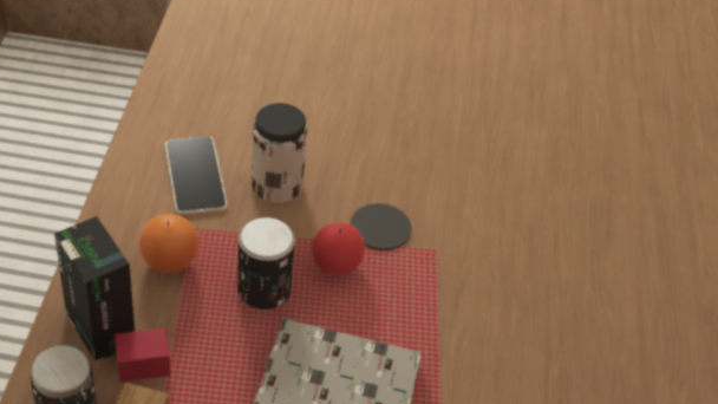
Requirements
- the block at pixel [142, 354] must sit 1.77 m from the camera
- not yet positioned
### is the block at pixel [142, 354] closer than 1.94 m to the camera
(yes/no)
Yes.

